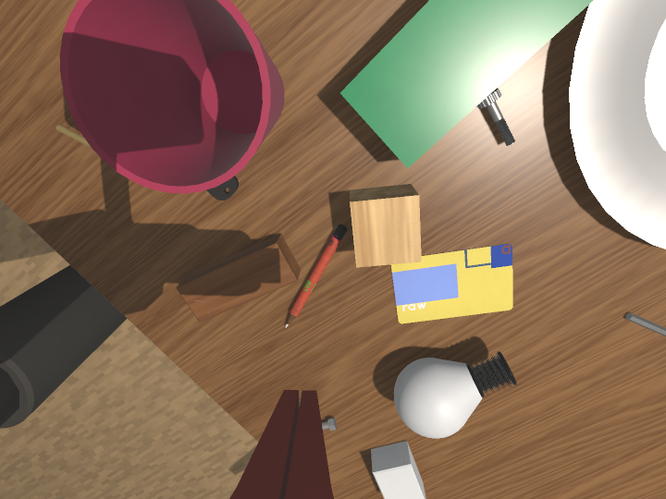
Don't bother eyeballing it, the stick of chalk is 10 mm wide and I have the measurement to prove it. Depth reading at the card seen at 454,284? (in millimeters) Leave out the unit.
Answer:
288
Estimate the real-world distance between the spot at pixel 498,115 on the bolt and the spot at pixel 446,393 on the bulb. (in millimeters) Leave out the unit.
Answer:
183
